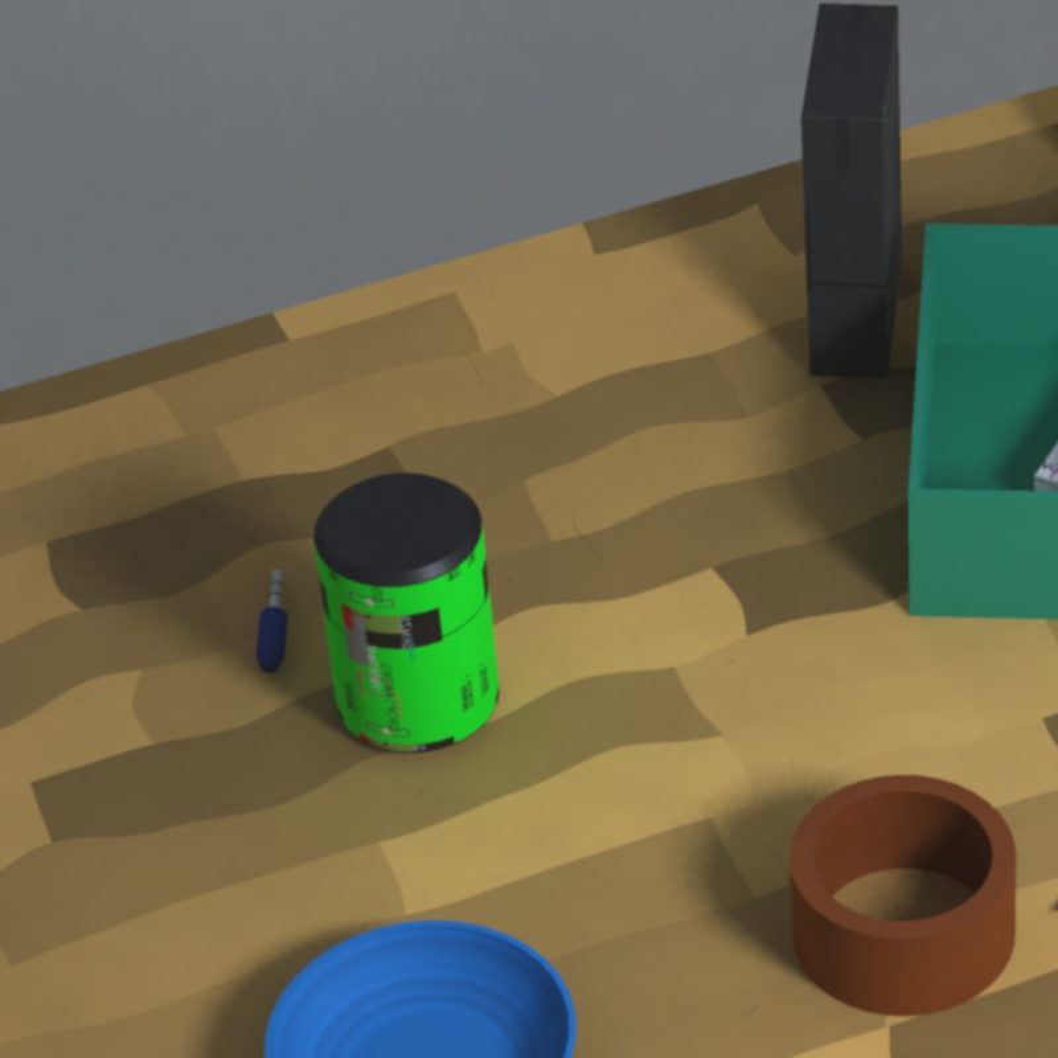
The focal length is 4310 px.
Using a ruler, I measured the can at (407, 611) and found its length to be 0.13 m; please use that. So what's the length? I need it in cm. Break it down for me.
Physical size ≈ 13.0 cm (from the question)
Answer: 13.0 cm
